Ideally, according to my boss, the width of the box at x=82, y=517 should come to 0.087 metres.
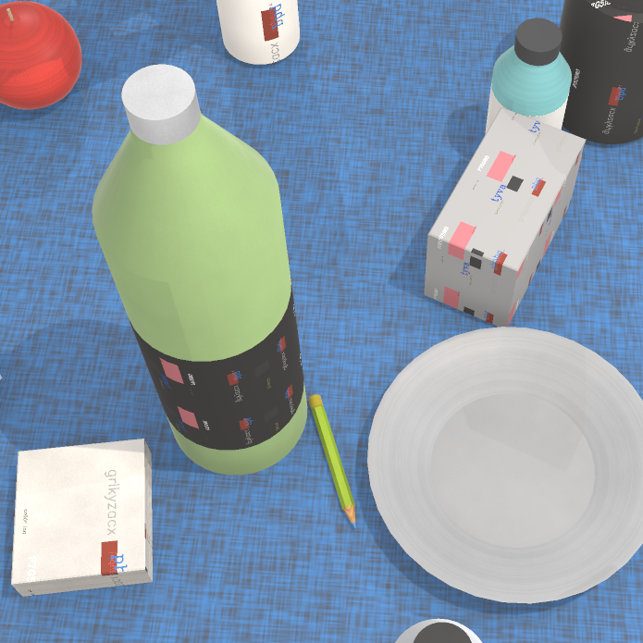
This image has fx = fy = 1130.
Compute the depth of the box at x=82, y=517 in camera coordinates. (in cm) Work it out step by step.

Actual size ≈ 7.9 cm
Edge pixels: (15, 518), (151, 516)
Size in pixels = √((151 - 15)² + (518 - 516)²) = 136 px
Depth = focal length · actual size / size in pixels = 1130 · 7.9 / 136 = 65.6 cm
